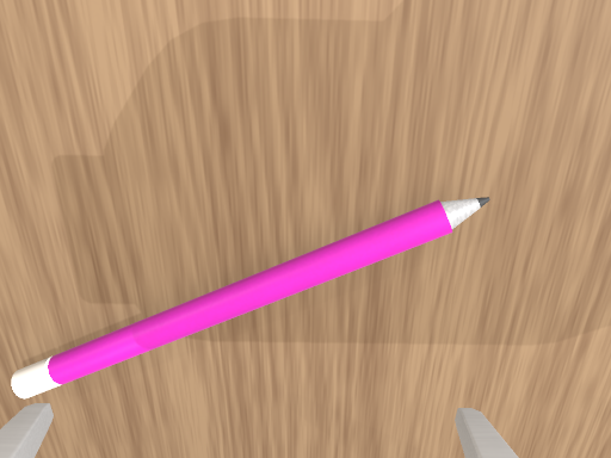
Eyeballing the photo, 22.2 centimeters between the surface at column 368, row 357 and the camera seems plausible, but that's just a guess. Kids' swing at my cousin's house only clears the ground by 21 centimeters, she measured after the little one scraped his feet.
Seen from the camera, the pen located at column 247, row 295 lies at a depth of 10.5 centimeters.
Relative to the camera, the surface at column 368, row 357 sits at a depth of 12.3 centimeters.
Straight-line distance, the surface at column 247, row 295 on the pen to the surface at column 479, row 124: 5.8 centimeters.
